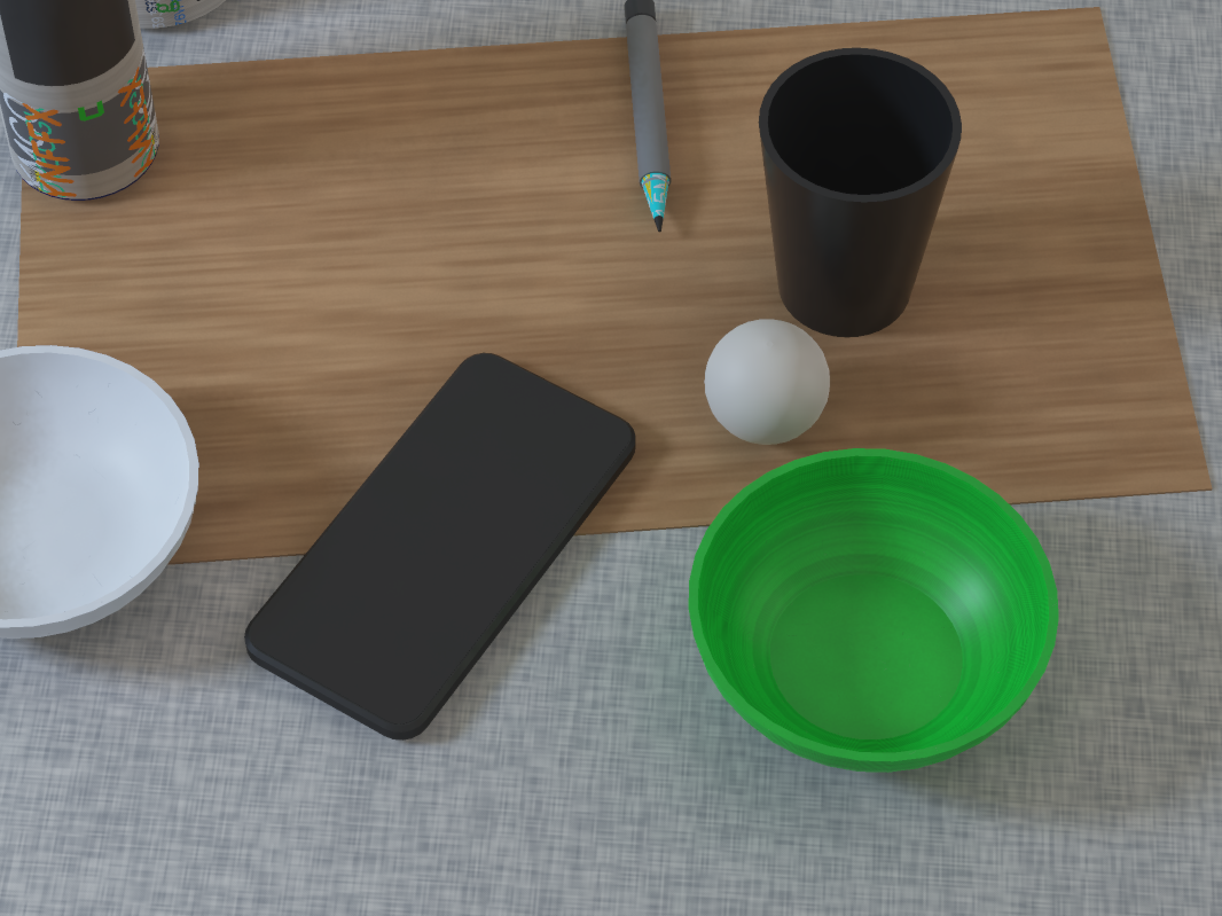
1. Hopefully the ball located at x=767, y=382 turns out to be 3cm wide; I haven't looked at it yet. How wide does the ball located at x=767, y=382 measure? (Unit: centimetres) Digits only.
4
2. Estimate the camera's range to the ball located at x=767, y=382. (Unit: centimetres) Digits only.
104
